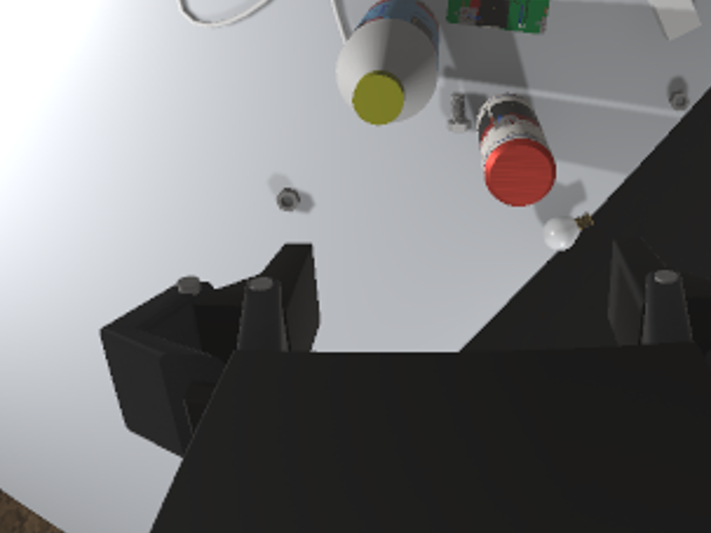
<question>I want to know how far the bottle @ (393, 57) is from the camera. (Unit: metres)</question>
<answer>0.44m</answer>
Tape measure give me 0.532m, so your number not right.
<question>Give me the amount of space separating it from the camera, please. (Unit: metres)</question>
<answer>0.532m</answer>
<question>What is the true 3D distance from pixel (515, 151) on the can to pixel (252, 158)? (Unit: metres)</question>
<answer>0.327m</answer>
